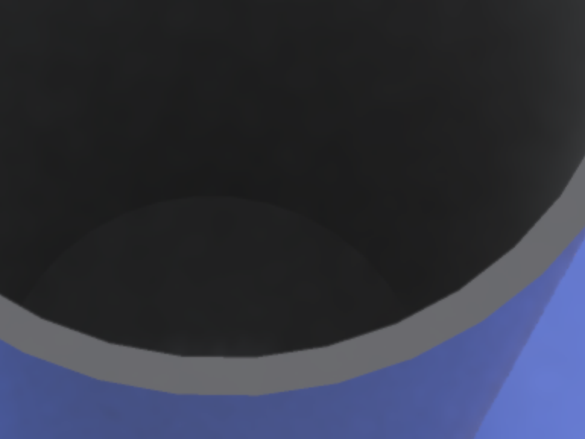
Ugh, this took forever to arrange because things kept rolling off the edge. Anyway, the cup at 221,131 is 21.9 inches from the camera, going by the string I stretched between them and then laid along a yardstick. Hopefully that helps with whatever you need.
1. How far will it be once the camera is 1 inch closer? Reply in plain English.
That would be 20.9 inches.
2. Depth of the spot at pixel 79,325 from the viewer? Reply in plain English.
It's 22.3 inches away.
